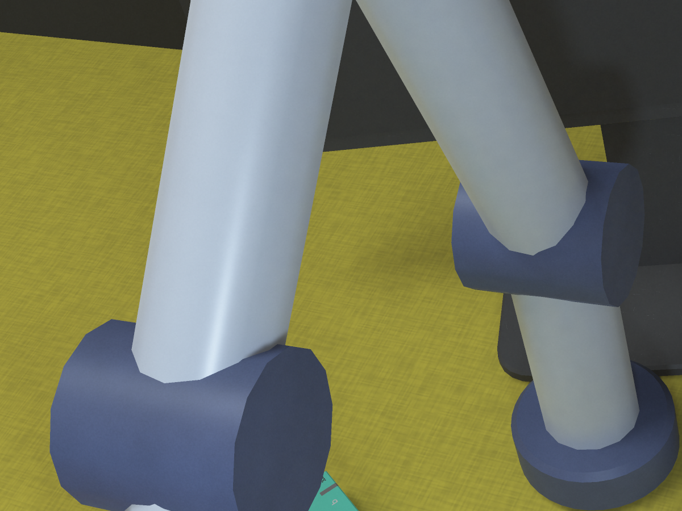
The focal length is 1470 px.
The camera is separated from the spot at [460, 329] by 99.4 centimeters.
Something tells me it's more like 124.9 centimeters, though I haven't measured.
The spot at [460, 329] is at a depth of 99.4 centimeters.
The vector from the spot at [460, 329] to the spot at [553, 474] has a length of 17.1 centimeters.
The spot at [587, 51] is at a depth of 85 centimeters.
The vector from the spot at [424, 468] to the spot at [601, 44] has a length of 28.3 centimeters.
